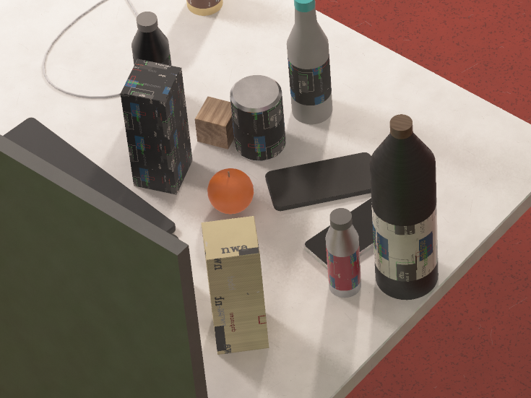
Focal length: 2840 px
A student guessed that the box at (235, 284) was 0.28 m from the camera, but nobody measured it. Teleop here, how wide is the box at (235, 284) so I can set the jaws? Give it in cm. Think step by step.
Distance from the camera ≈ 376.2 cm
Edge pixels: (209, 288), (262, 282)
Size in the image = √((262 − 209)² + (288 − 282)²) = 53 px
Physical size = distance from the camera × size in the image ÷ focal length = 376.2 × 53 ÷ 2840 = 7.0 cm
